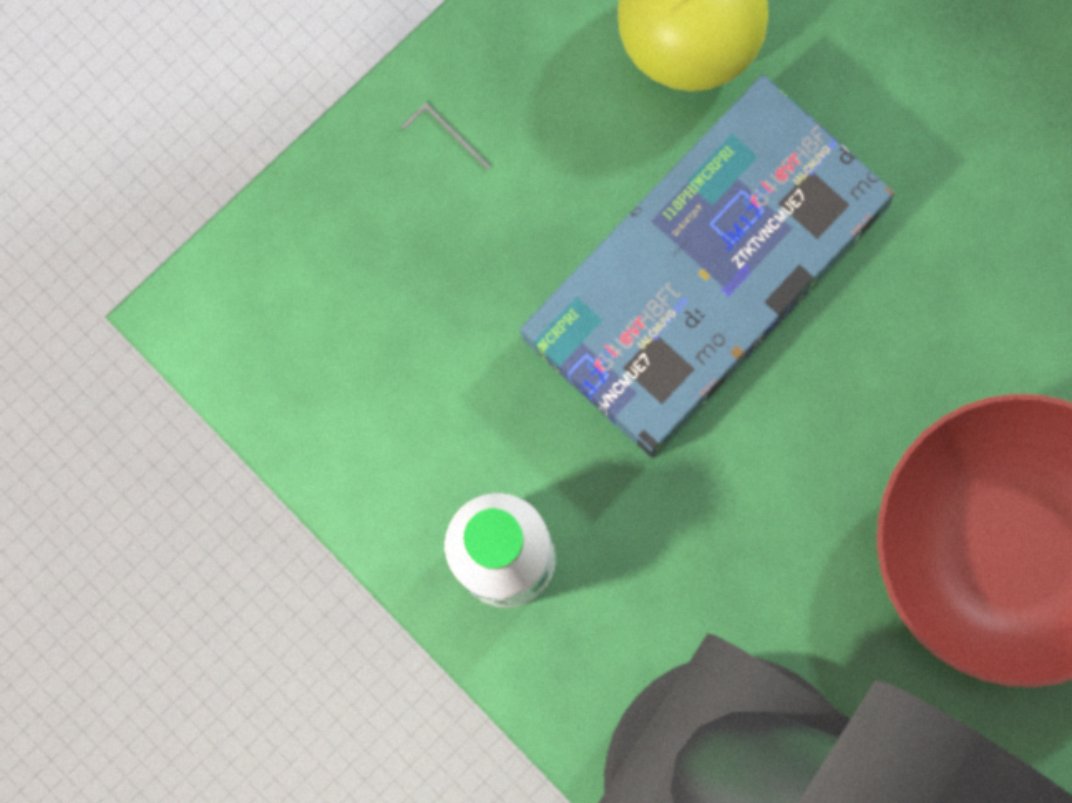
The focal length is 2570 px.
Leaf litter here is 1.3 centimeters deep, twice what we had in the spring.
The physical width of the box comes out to 10 centimeters.
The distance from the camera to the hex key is 142 centimeters.
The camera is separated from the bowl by 139 centimeters.
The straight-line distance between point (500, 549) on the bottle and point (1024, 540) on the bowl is 30 centimeters.
